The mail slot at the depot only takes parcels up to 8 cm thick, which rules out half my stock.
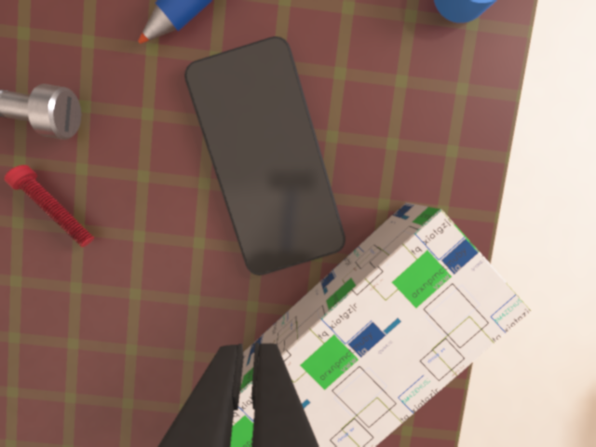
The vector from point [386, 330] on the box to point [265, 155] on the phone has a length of 12.6 cm.
